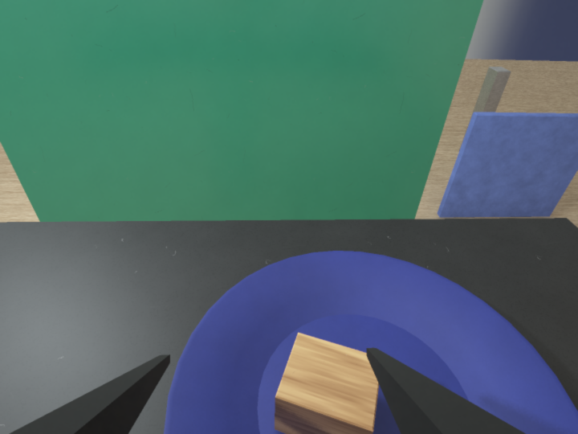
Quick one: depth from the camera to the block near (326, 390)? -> roughly 0.178 m
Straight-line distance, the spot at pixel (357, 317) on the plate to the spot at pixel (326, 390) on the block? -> roughly 0.089 m
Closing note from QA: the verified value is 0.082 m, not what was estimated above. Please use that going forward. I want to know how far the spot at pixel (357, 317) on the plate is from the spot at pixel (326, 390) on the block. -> 0.082 m
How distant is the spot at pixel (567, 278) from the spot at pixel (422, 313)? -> roughly 0.14 m
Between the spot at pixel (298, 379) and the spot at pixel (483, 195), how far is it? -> roughly 1.607 m
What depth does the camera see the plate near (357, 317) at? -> roughly 0.239 m
